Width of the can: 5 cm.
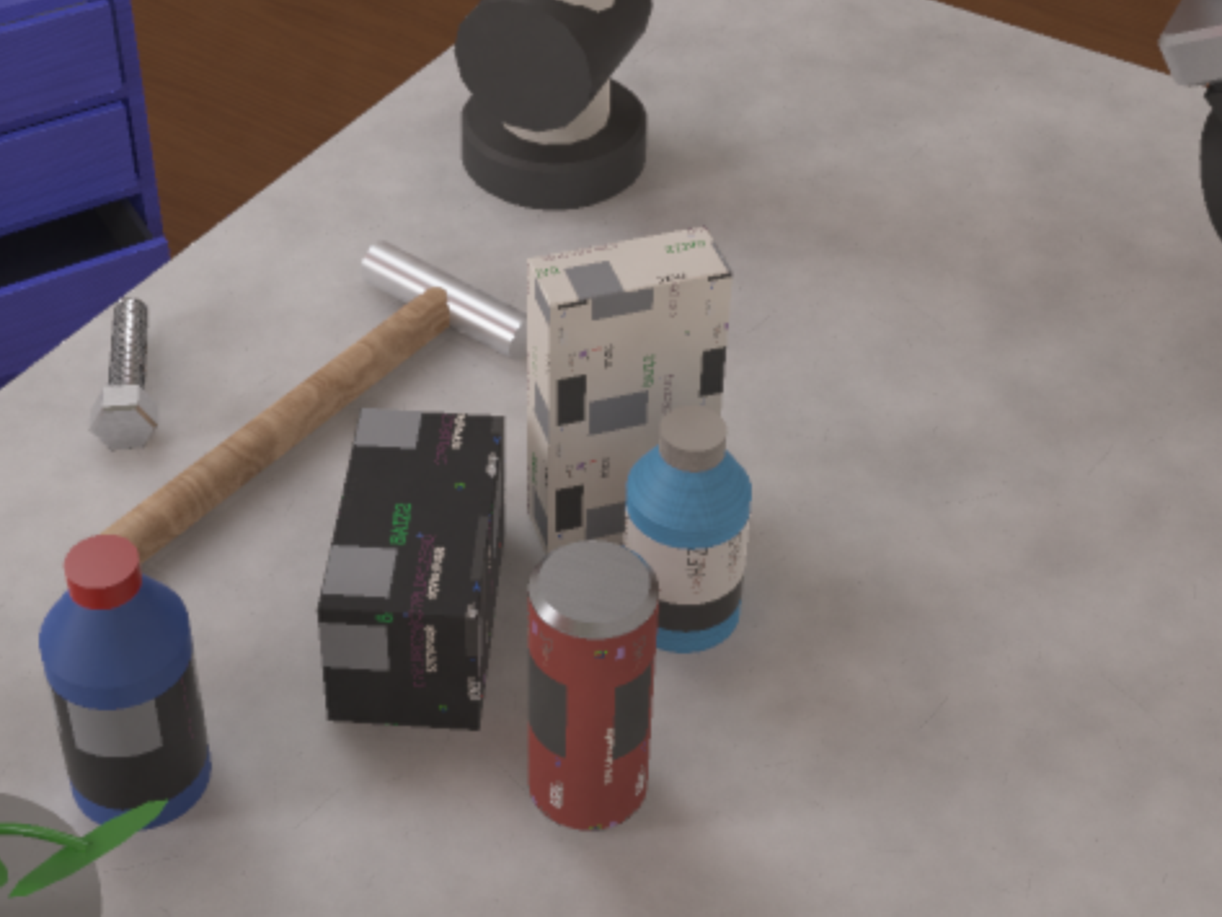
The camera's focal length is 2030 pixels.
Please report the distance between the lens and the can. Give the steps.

Physical size ≈ 5.0 cm (your figure)
Edge pixels: (528, 685), (652, 685)
Size in pixels = 652 − 528 = 124 px
Distance = focal length × physical size ÷ size in pixels = 2030 × 5.0 ÷ 124 = 81.9 cm
